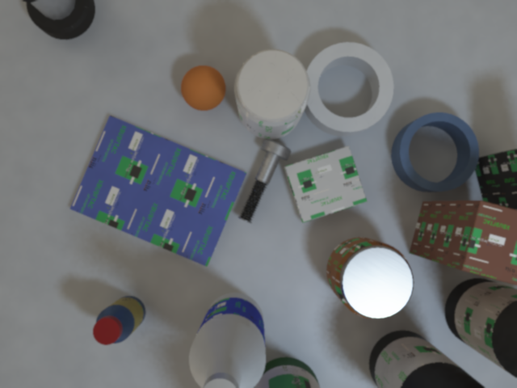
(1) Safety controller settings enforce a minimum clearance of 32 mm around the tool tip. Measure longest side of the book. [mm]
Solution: Roughly 191 mm
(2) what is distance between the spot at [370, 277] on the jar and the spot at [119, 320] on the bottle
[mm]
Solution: Roughly 286 mm
